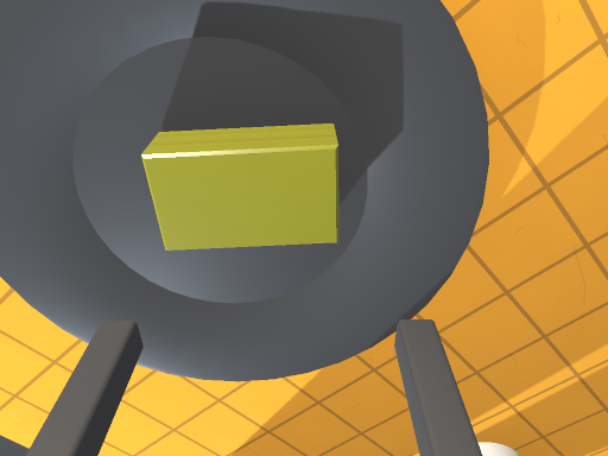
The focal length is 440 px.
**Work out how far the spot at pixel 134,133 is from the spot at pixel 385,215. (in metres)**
0.109 m

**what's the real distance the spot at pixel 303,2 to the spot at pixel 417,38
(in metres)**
0.04 m

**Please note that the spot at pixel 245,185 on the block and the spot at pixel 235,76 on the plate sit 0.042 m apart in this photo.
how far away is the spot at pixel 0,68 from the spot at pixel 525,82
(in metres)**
0.194 m

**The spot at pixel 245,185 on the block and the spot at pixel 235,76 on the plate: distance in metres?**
0.042 m

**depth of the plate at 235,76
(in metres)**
0.166 m

